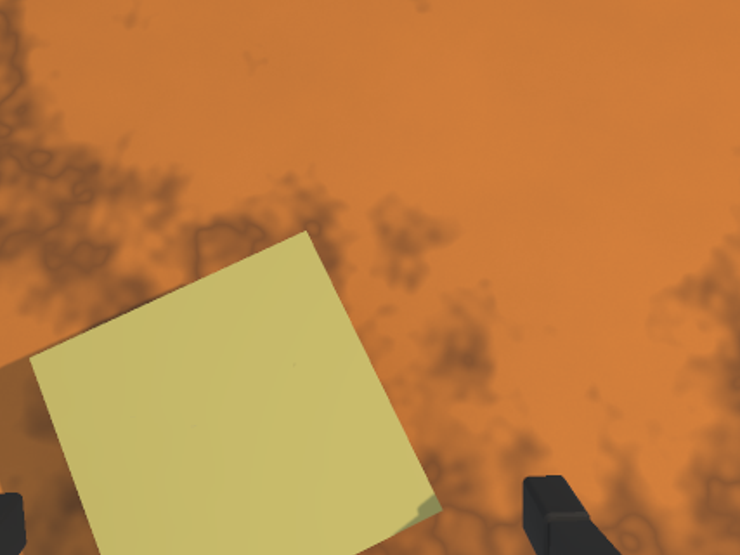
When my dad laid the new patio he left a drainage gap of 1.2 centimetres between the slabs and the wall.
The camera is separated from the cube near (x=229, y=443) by 16.2 centimetres.
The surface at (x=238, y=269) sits 17.1 centimetres from the camera.
